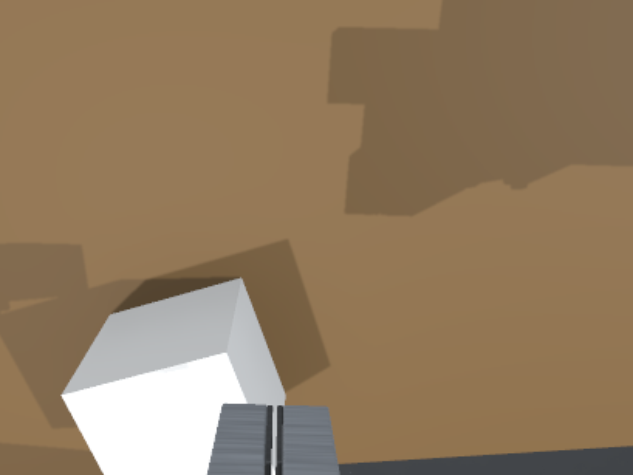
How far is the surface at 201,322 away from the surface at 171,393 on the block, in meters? 0.027 m
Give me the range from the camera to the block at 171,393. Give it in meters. 0.175 m
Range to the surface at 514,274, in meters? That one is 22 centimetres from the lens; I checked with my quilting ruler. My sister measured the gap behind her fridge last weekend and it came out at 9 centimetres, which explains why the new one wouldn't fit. 0.22 m
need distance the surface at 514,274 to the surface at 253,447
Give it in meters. 0.138 m
